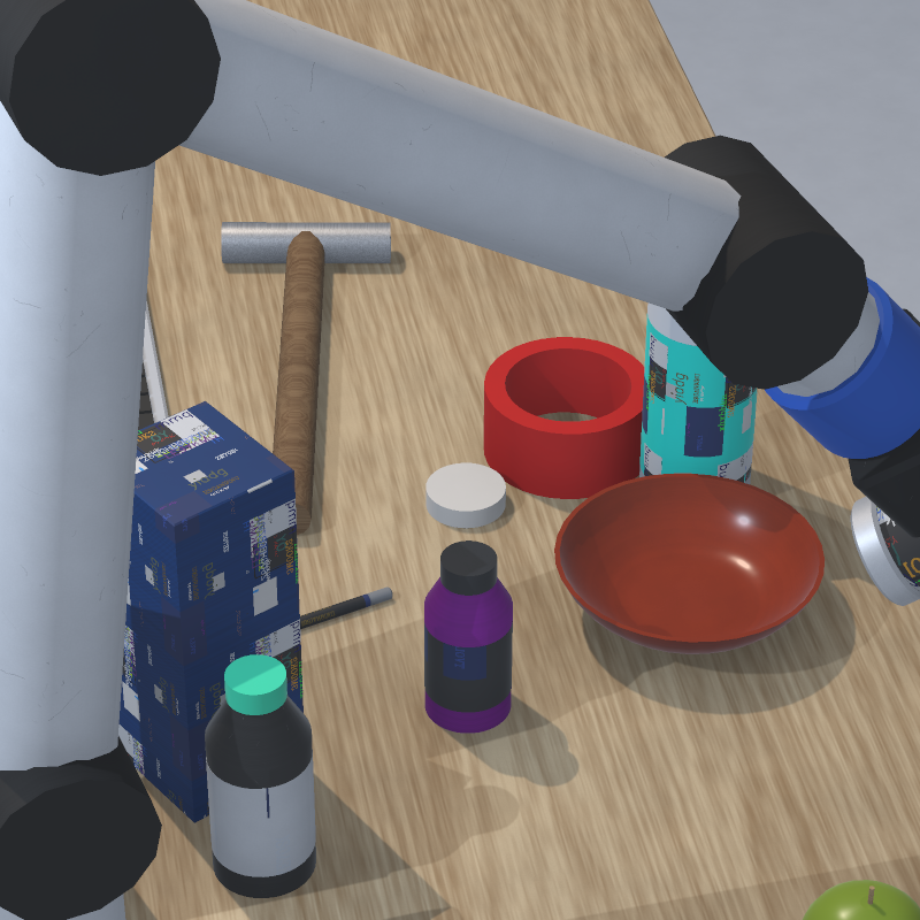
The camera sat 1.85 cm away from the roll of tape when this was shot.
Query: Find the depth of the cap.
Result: 1.76 metres from the camera.
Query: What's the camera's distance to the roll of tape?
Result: I think there's been a mix-up: it looks like 1.85 metres, not 1.85 cm.
